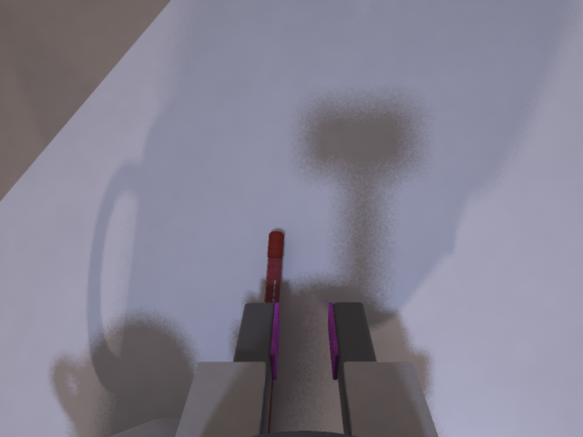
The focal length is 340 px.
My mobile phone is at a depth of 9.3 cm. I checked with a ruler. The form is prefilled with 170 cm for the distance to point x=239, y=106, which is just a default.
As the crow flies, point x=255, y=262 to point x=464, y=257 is 10.6 cm.
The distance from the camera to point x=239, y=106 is 22.6 cm.
